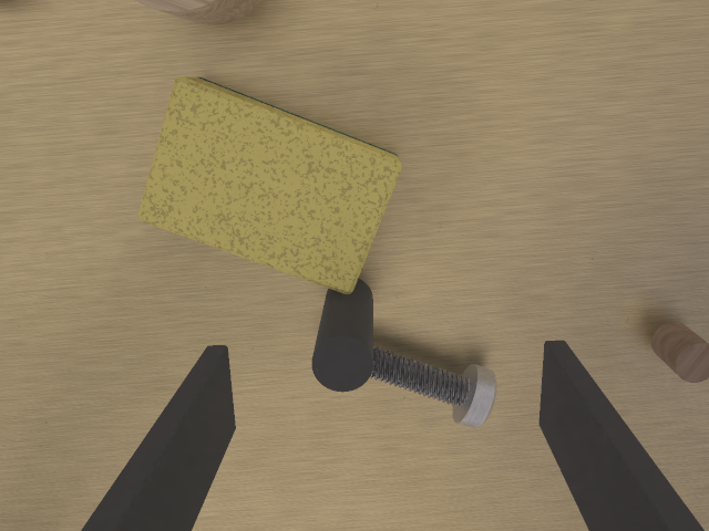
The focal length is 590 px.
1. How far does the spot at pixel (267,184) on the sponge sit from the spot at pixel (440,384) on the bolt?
126 mm
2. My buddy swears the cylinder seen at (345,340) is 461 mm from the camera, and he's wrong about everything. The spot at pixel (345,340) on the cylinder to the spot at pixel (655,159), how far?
171 mm
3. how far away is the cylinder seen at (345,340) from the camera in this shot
224 mm
